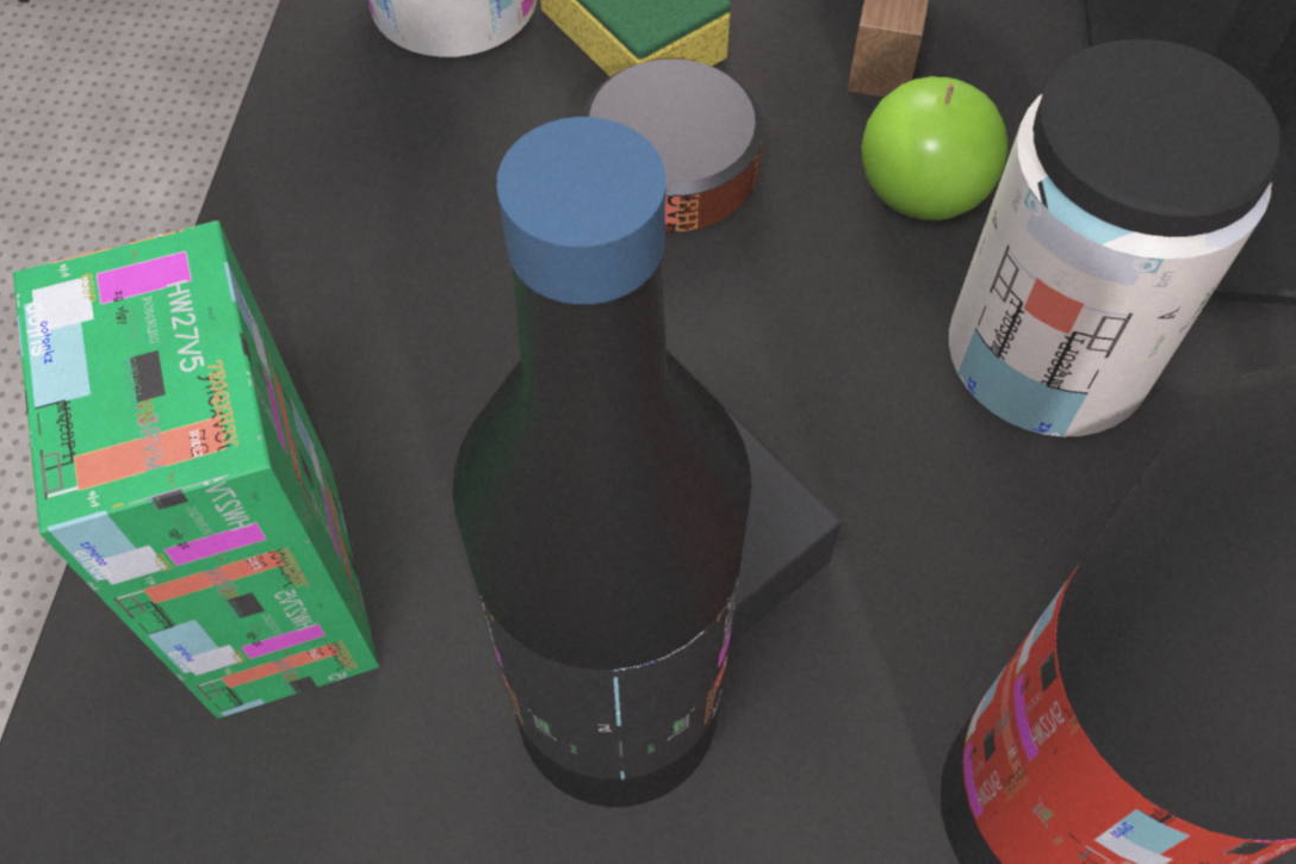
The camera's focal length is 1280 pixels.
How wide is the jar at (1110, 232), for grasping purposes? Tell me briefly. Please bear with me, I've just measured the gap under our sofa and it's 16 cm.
Roughly 8.7 cm.
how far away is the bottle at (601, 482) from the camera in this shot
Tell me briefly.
I'd say 28 cm.
